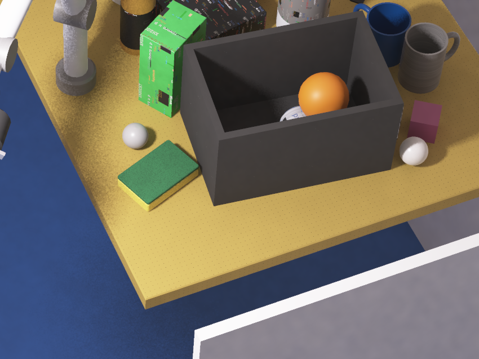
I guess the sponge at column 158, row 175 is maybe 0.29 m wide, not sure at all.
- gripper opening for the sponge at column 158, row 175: 0.08 m
